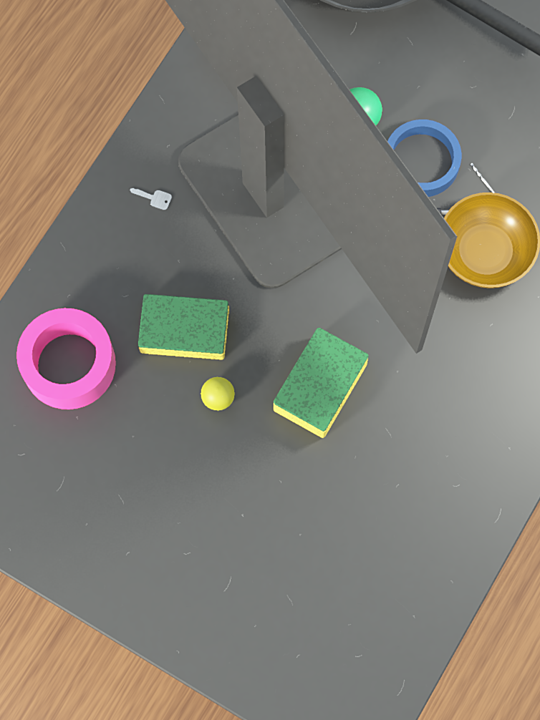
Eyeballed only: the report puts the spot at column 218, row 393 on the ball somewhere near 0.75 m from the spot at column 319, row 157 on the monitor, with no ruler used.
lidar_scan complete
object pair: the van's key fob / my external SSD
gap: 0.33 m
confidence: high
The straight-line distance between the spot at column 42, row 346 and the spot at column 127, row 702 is 0.99 m.
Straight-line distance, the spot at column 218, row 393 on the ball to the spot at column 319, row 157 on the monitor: 0.34 m.
